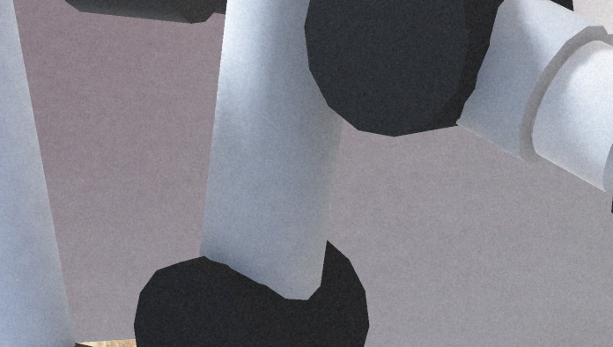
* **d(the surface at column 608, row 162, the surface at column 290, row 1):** 18.1 cm.
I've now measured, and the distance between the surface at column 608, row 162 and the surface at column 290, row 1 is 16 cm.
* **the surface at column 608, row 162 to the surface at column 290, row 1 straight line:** 16 cm.
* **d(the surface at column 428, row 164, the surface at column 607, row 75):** 144.2 cm.
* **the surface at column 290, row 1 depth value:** 52.1 cm.
